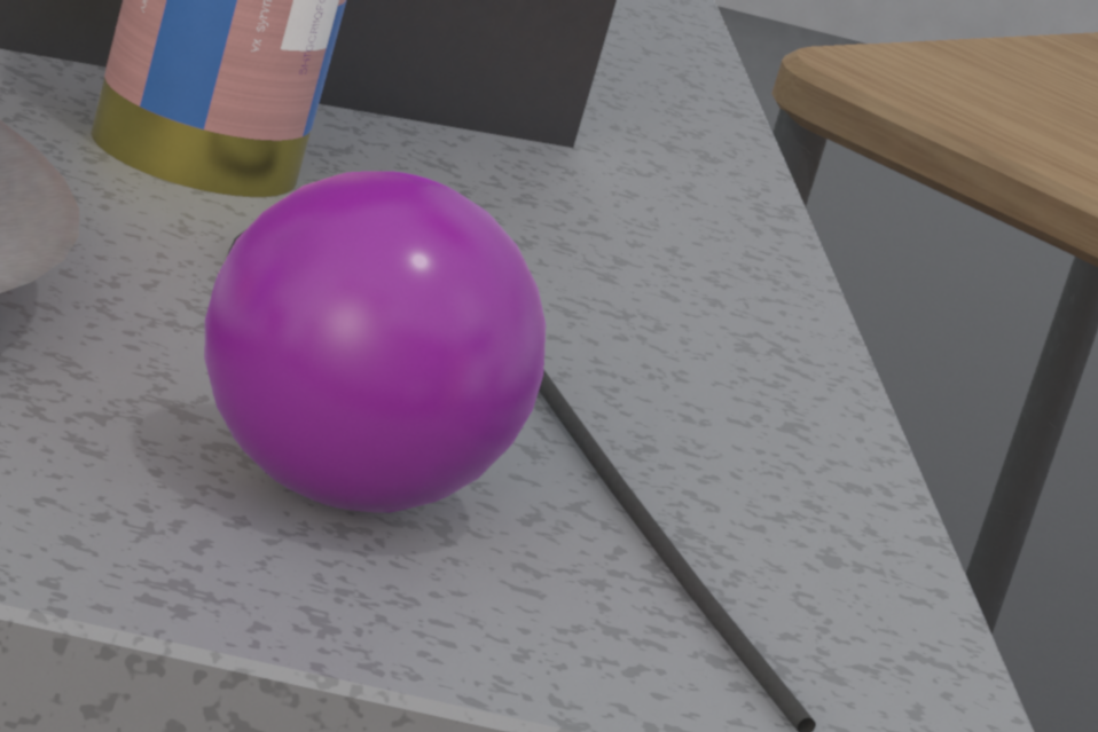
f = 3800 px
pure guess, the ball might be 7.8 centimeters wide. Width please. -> 6.5 centimeters
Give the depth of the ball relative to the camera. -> 71 centimeters
